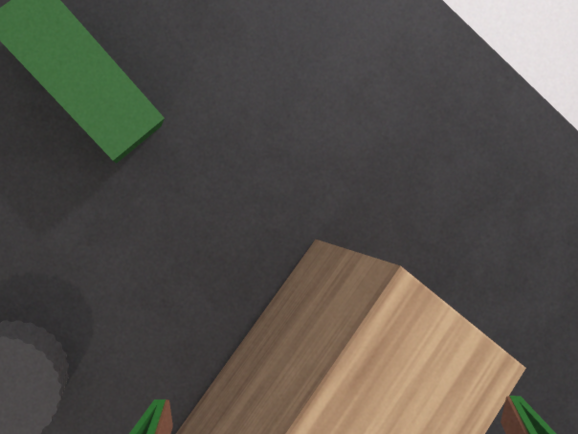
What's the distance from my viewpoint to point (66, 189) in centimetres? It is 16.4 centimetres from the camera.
16.4 centimetres
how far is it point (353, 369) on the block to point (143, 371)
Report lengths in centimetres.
8.3 centimetres
